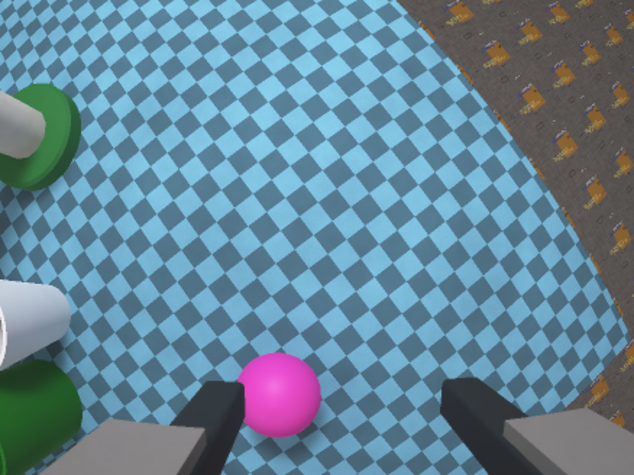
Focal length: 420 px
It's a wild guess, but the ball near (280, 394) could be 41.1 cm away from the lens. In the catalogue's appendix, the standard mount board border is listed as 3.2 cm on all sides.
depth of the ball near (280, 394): 23.5 cm
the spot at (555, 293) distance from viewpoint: 29.5 cm
